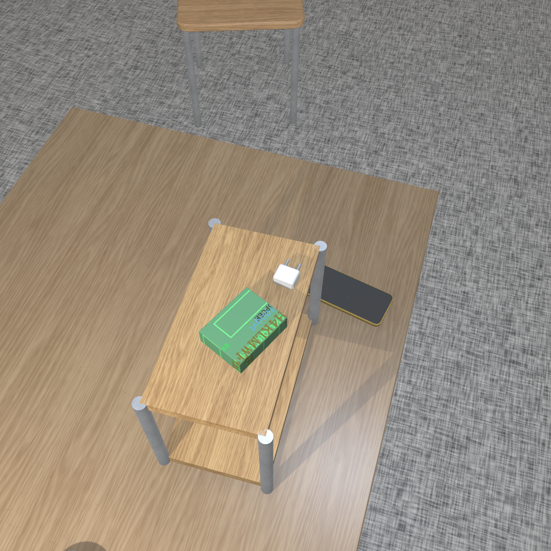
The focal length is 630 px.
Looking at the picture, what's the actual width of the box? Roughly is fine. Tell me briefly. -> For the box, the width is 0.1m.
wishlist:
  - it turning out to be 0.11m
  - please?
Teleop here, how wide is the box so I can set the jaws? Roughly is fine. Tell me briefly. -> Edge to edge, the box spans 0.1m.
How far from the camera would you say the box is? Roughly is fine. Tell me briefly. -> The box has a depth from the camera of 0.85m.
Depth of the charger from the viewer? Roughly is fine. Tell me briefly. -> The charger is at a depth of 0.91m.
